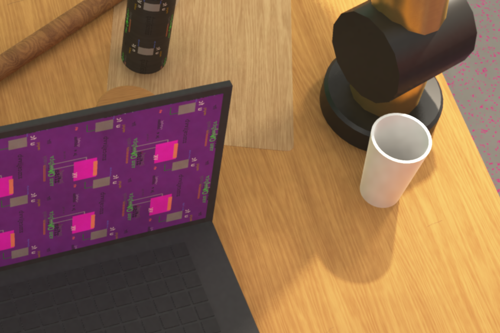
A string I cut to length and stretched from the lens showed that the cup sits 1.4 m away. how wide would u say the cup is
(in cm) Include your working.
Depth = 140.0 cm (as stated)
Edge pixels: (366, 155), (420, 166)
Apparent size = sqrt((420 - 366)**2 + (166 - 155)**2) = 55 px
Focal length ~ 1340 px
Actual size = depth * apparent size / focal length = 140.0 * 55 / 1340 = 5.7 cm
